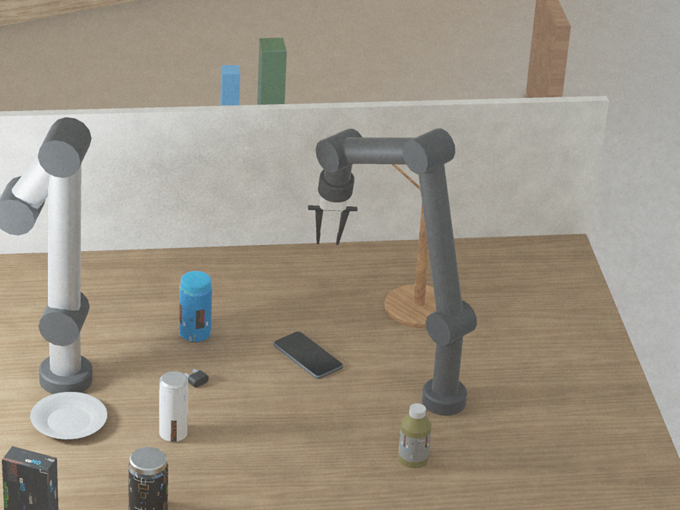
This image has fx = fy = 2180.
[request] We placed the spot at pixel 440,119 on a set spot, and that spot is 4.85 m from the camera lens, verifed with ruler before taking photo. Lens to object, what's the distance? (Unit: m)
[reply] 4.85
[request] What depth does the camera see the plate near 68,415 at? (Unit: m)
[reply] 4.41
